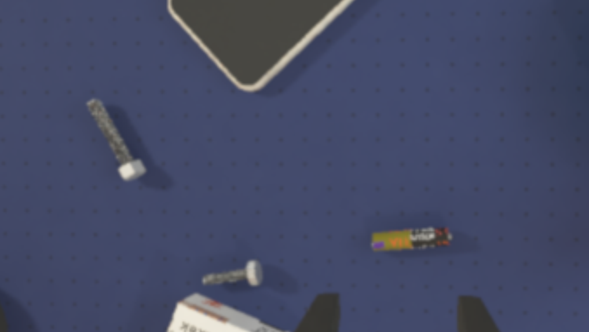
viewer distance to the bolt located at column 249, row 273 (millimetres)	348
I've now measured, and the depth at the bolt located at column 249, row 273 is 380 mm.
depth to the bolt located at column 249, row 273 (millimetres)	380
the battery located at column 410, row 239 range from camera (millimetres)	360
